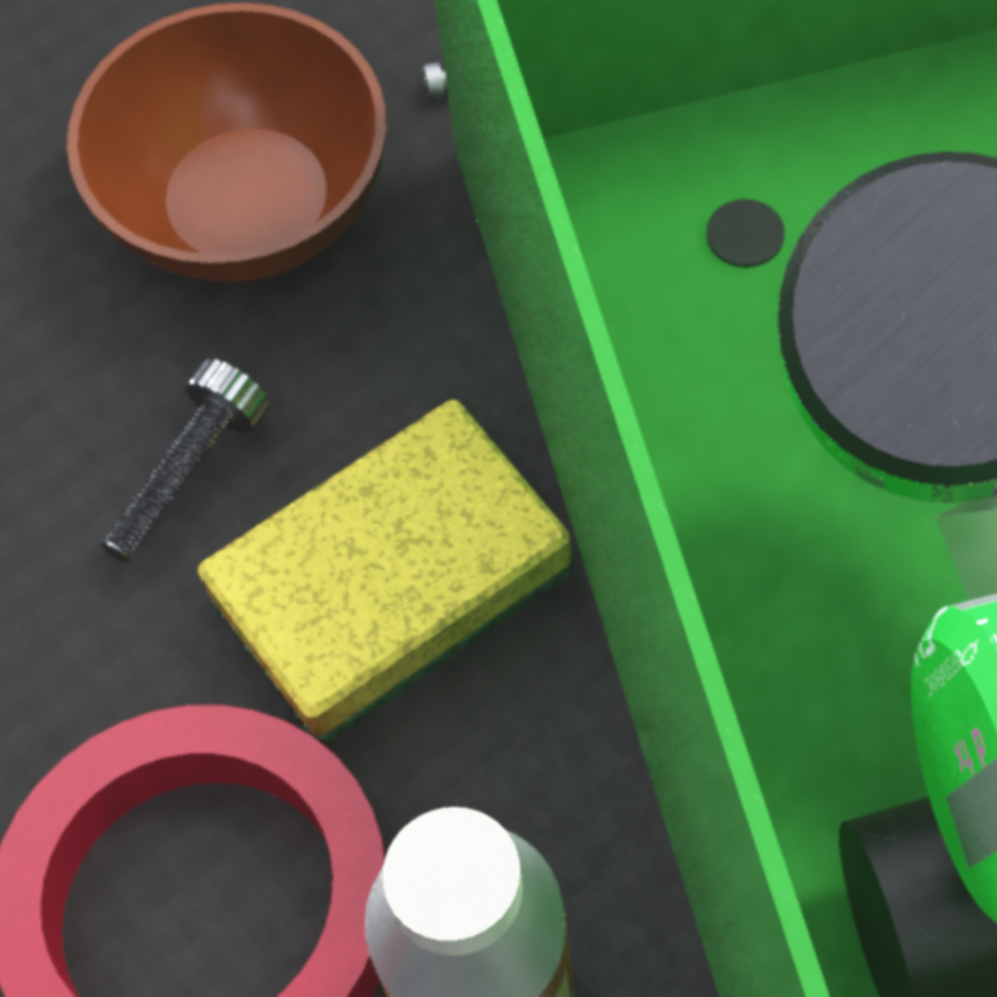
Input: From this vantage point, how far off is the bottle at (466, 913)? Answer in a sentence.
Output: I'd say 50 cm.
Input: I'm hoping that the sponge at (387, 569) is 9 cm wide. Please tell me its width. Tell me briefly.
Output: Around 6 cm, I'd say.
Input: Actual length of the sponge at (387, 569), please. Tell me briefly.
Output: Approximately 9 cm.
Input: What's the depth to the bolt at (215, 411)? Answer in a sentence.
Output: Its depth is about 67 cm.
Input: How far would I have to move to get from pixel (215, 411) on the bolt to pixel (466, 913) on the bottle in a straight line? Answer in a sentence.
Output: It comes to 22 cm.
